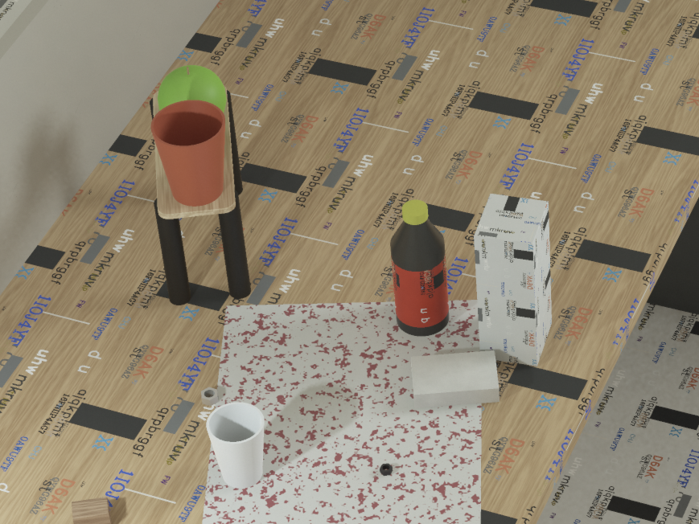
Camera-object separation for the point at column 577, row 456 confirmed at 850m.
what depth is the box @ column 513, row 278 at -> approximately 3.03m
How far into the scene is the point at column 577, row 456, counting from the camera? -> It looks closer to 3.98m, so I'd double-check that 850m.
